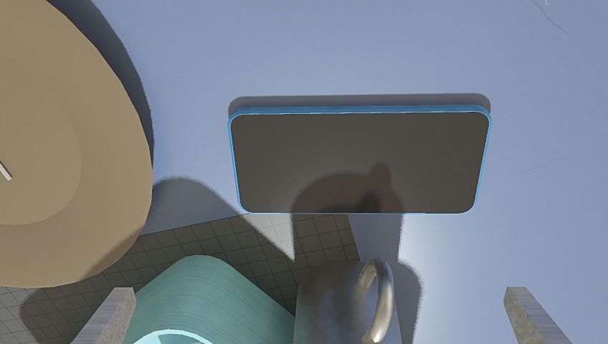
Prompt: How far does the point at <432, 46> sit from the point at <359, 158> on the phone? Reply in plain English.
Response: Close to 3 inches.

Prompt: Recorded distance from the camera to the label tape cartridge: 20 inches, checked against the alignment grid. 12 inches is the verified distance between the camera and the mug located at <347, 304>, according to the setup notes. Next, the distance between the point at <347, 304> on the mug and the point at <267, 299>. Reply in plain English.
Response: 3 inches

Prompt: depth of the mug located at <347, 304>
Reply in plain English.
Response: I'll go with the given 12 inches.

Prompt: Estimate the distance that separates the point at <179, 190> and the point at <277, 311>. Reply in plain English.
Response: I get 5 inches.

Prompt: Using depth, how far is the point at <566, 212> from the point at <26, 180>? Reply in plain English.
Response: I get 15 inches.

